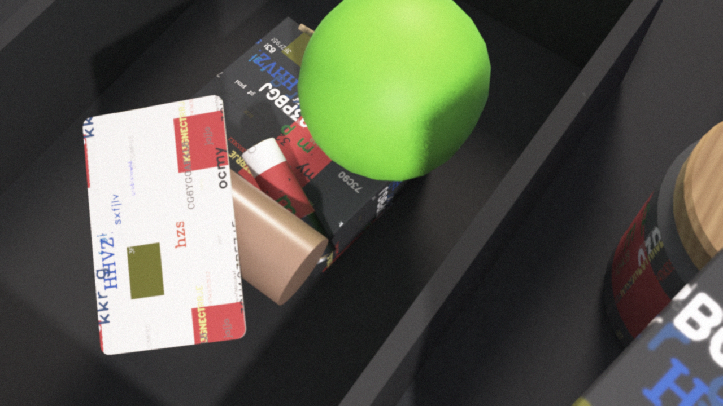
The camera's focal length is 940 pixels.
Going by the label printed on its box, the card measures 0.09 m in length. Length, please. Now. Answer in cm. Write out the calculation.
True size ≈ 9.0 cm, as given
Answer: 9.0 cm
